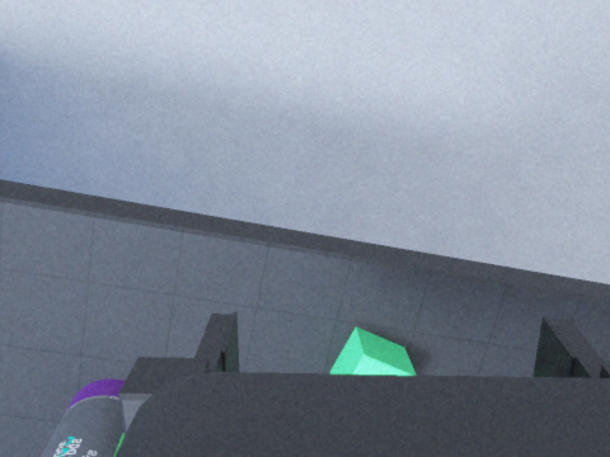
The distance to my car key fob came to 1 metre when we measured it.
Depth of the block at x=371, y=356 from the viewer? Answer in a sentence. It's about 0.278 metres away.
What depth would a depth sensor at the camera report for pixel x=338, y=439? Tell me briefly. Depth: 0.089 metres.
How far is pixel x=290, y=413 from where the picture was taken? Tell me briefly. Close to 0.095 metres.
